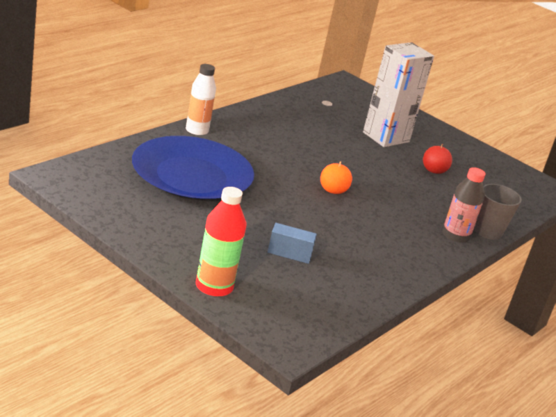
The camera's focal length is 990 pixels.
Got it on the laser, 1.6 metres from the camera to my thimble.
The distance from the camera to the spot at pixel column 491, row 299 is 3.3 metres.
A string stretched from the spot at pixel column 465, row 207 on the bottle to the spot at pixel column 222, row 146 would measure 0.5 metres.
